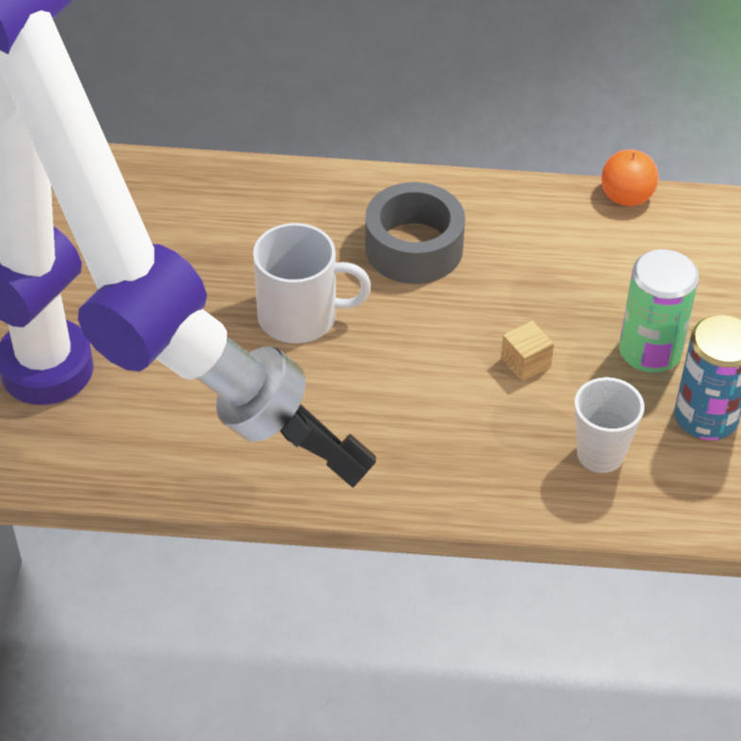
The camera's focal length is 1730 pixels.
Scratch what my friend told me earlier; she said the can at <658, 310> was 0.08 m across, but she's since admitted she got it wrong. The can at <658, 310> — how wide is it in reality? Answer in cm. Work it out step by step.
Depth ≈ 172.6 cm
Edge pixels: (627, 305), (689, 317)
Apparent size = √((689 - 627)² + (317 - 305)²) = 63 px
Physical size = depth × apparent size / focal length = 172.6 × 63 / 1730 = 6.3 cm
